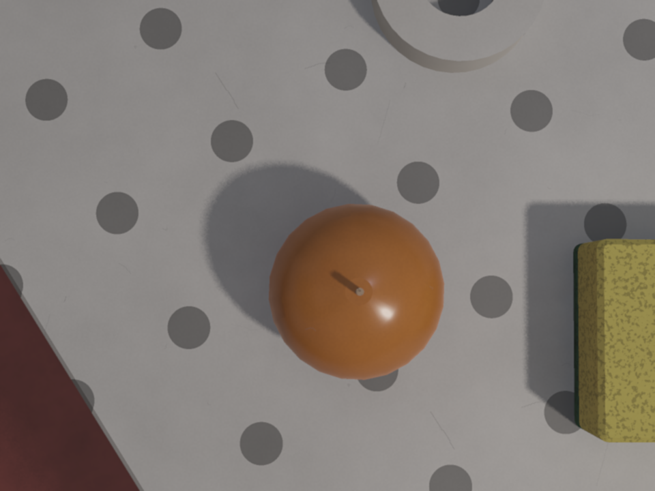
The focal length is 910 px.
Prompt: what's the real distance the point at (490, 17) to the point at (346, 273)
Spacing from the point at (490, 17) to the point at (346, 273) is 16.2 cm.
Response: 16.2 cm.

